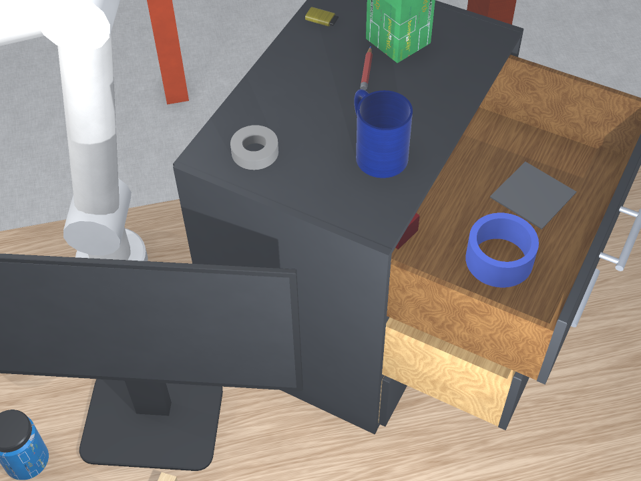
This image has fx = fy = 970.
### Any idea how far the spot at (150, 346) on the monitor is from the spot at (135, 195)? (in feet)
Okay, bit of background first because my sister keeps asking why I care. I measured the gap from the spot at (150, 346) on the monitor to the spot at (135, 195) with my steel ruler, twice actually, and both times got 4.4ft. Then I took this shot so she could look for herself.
4.4

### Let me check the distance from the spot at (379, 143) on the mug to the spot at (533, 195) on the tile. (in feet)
0.9

